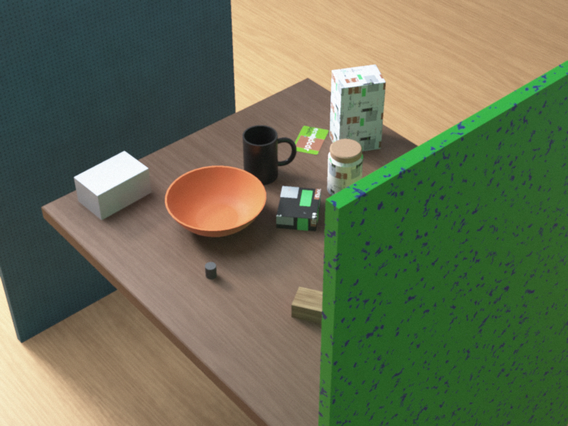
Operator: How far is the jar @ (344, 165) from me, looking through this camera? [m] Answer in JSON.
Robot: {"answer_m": 1.74}
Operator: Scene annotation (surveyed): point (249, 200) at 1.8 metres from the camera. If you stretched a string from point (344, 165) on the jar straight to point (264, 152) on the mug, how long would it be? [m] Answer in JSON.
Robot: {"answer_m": 0.16}
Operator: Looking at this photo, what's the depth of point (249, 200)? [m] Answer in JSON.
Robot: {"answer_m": 1.8}
